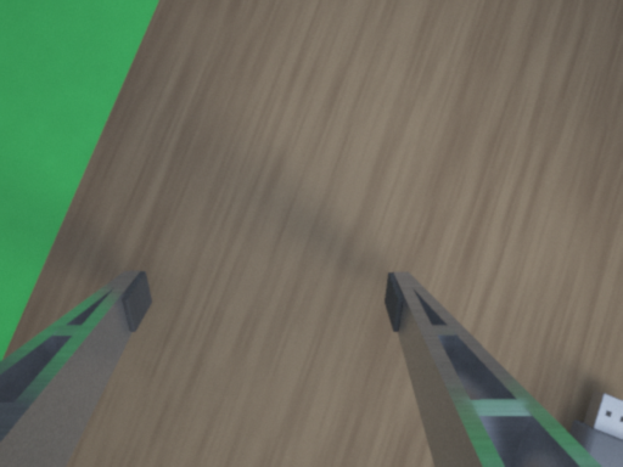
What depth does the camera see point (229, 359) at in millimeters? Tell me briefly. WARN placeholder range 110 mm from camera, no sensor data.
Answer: Around 126 mm.
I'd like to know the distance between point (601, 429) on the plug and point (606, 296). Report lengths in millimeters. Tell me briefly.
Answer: Around 44 mm.
